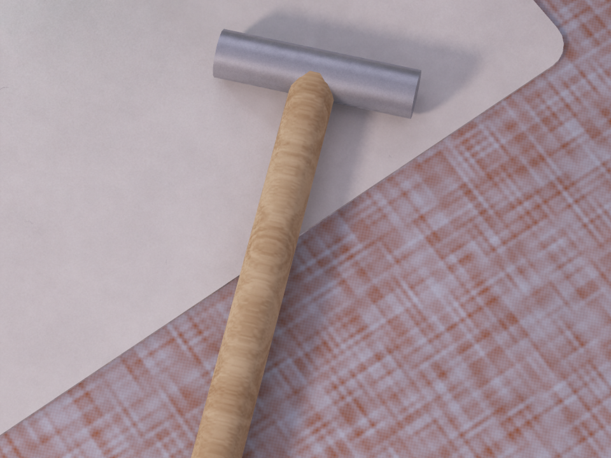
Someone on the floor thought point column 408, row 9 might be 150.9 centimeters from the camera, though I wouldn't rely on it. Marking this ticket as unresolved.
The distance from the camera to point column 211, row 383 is 108.8 centimeters.
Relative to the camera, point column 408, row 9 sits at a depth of 118.9 centimeters.
